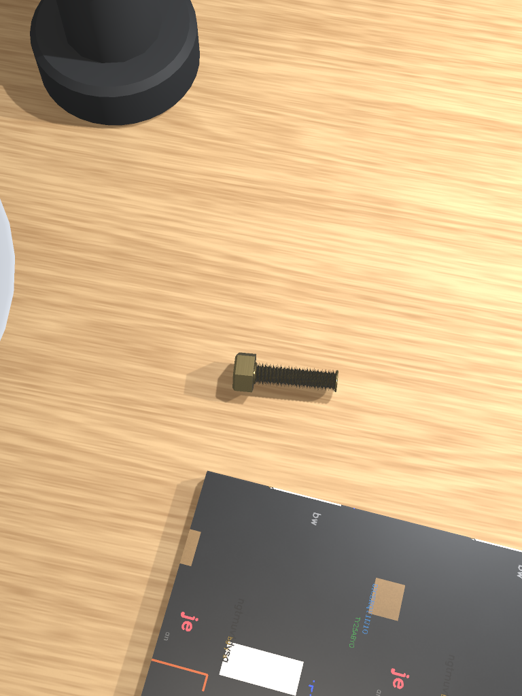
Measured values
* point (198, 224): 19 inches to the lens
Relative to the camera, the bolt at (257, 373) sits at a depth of 17.4 inches.
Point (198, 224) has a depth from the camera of 19 inches.
